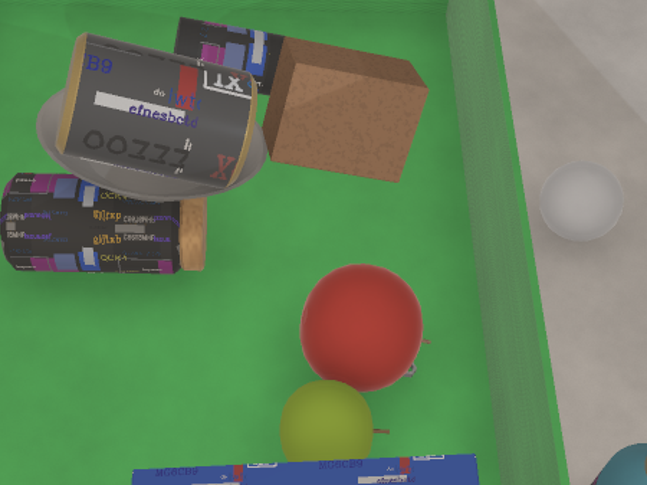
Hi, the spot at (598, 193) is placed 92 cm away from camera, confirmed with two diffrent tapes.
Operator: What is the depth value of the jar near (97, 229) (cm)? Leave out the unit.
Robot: 85.2
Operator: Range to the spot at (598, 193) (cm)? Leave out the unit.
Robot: 92
